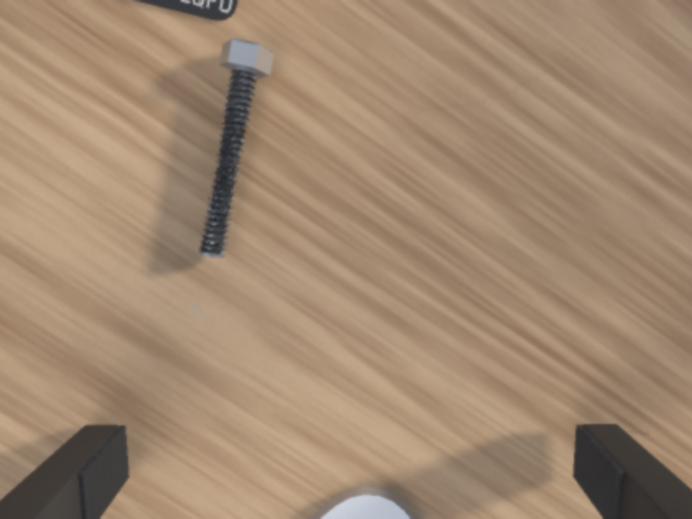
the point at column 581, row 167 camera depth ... 10.6cm
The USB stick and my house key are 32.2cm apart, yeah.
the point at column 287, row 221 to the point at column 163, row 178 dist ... 2.4cm
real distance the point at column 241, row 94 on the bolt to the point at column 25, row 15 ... 4.2cm
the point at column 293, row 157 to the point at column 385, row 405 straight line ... 5cm
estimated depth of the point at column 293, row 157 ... 10.5cm
